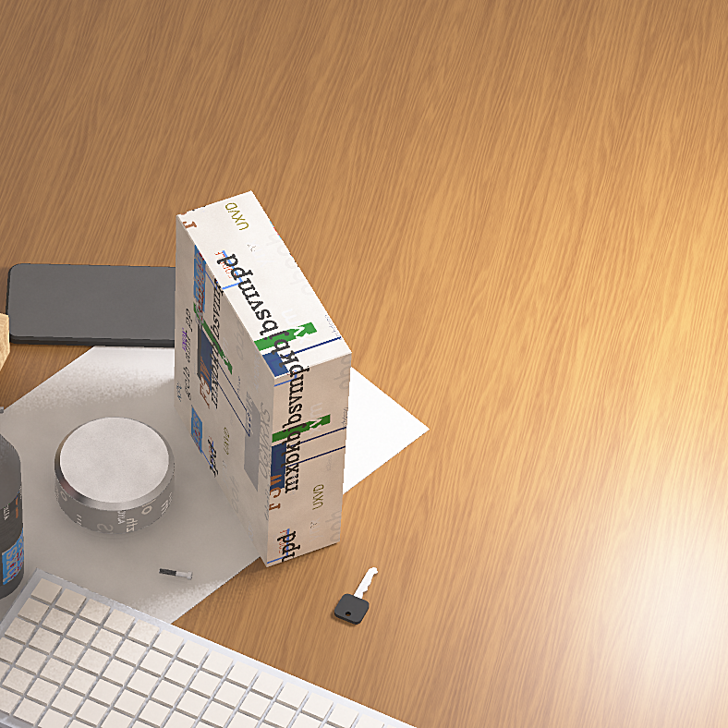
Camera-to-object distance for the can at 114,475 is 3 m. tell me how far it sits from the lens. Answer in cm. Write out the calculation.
Depth ≈ 300.0 cm (from the question)
No estimate is needed, so the answer is 300.0 cm.
